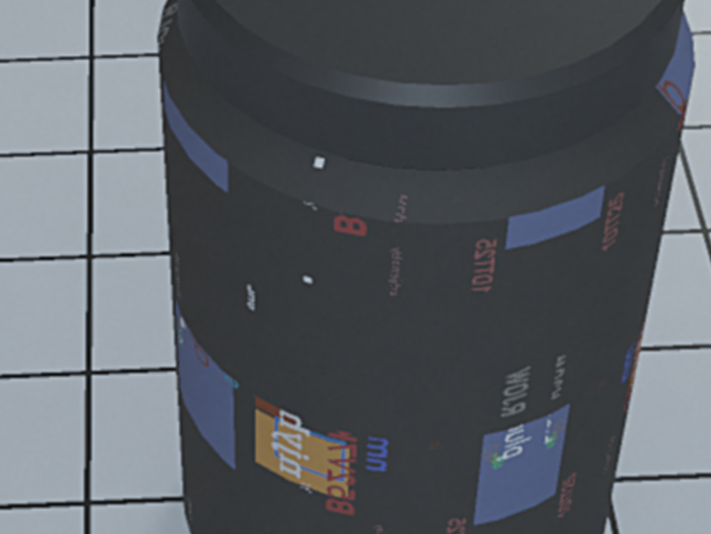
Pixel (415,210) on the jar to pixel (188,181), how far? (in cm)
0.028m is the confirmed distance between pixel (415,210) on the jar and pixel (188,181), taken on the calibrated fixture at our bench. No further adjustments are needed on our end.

2.8 centimeters

